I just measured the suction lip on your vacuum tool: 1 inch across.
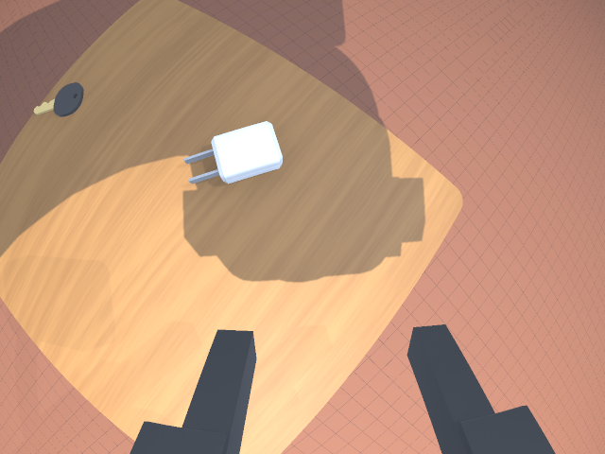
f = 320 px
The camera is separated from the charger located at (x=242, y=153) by 6 inches.
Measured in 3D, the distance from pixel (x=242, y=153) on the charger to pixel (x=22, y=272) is 7 inches.
